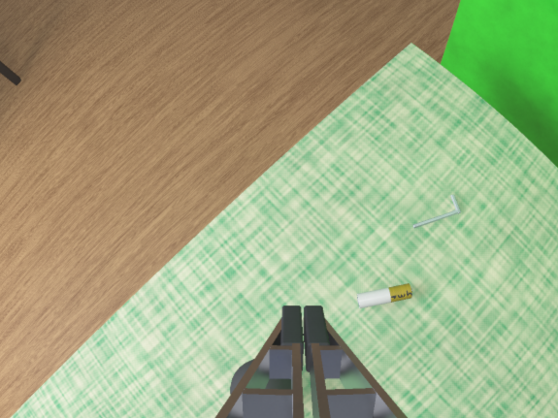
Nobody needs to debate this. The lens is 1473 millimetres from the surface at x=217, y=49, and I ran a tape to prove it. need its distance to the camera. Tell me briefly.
The depth at the surface at x=217, y=49 is 1473 millimetres.
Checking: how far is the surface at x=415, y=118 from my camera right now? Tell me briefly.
The depth of the surface at x=415, y=118 is 403 millimetres.
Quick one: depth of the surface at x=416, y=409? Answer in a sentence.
The surface at x=416, y=409 has a depth from the camera of 327 millimetres.
